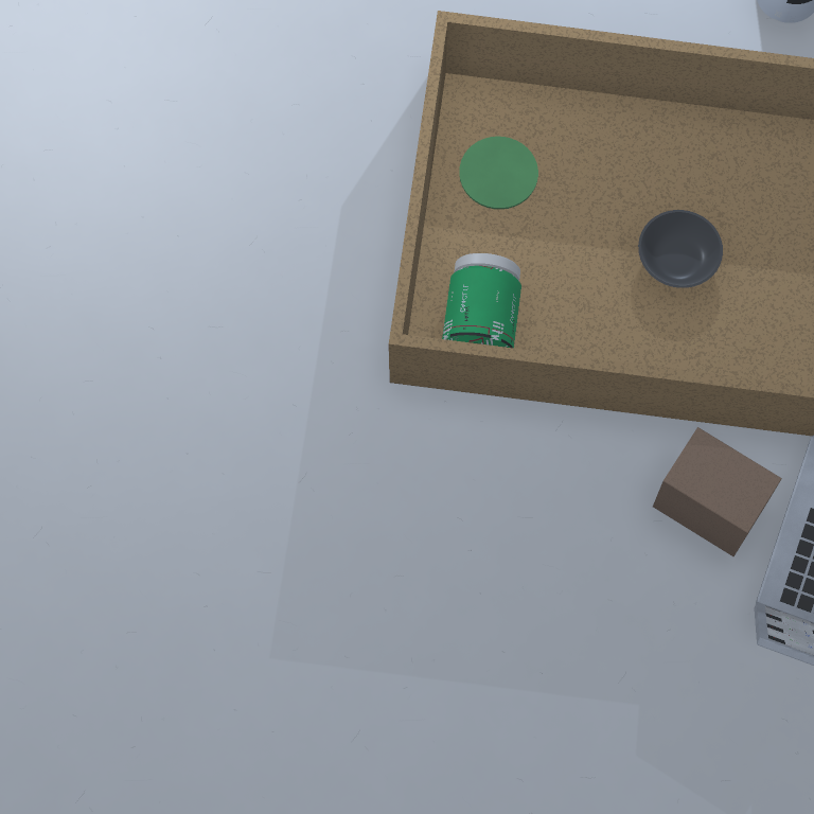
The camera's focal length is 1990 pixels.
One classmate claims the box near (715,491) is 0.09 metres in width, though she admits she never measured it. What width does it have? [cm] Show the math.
Depth ≈ 207.1 cm
Edge pixels: (673, 465), (757, 517)
Span in the image = √((757 - 673)² + (517 - 465)²) = 99 px
Real span = depth × span in the image / focal length = 207.1 × 99 / 1990 = 10.3 cm
